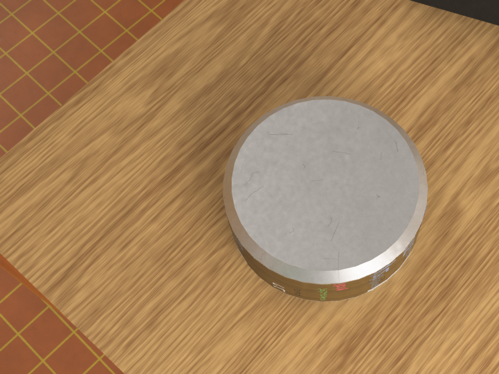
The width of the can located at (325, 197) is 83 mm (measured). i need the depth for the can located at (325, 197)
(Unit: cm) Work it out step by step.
Real size ~ 8.3 cm (given)
Edge pixels: (223, 198), (426, 198)
Apparent size = 426 - 223 = 203 px
Focal length ~ 770 px
Depth = focal length * real size / apparent size = 770 * 8.3 / 203 = 31.5 cm
